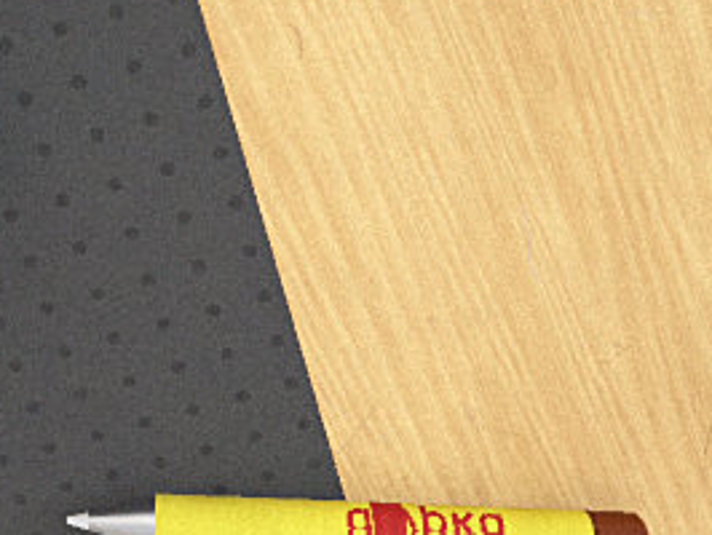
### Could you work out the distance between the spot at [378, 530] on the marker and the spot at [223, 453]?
3.7 centimetres

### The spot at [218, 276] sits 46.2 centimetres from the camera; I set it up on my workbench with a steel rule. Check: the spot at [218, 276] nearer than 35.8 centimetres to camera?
No

